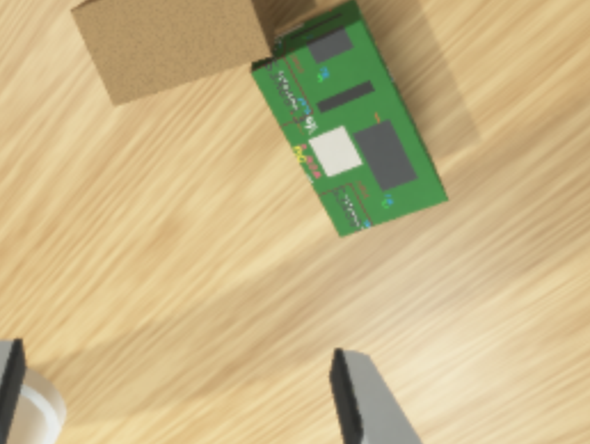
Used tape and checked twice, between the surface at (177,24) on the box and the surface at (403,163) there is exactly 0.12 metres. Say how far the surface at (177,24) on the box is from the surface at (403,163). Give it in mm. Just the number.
120

